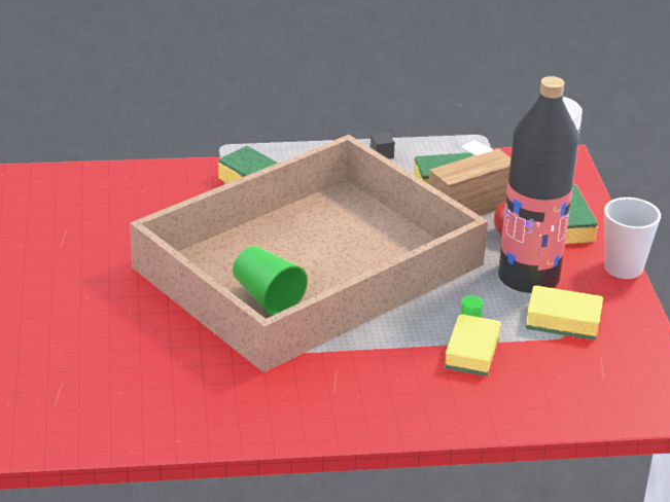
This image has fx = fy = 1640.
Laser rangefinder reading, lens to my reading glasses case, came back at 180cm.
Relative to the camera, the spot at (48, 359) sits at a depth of 213cm.
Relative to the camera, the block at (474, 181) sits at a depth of 241cm.
